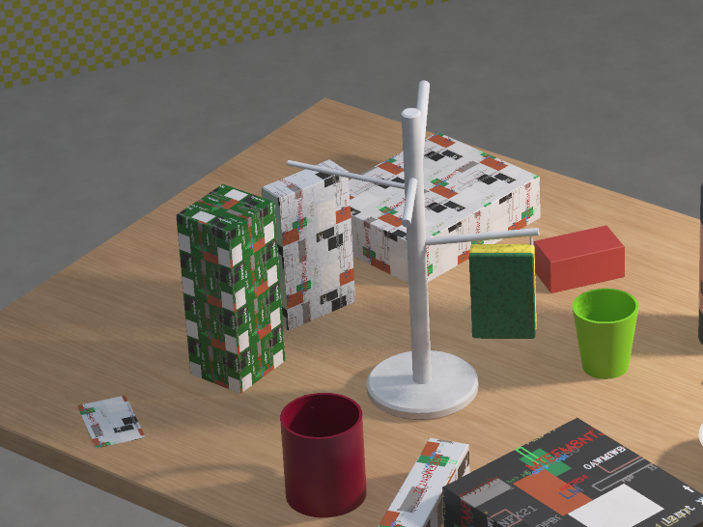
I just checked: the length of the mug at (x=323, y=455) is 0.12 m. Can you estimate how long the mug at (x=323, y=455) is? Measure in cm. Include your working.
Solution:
Actual size ~ 12.0 cm (from the question)
No estimate is needed, so the answer is 12.0 cm.
